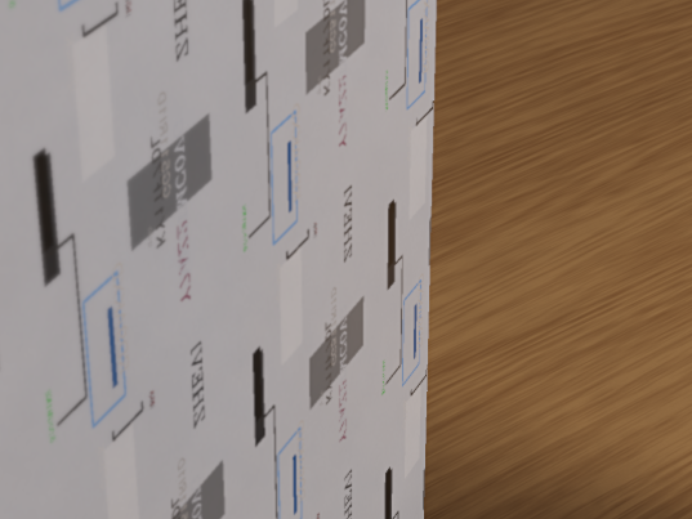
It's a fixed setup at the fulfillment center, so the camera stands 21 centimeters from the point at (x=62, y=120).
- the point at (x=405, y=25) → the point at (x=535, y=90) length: 43.8 centimeters.
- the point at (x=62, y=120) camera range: 21 centimeters.
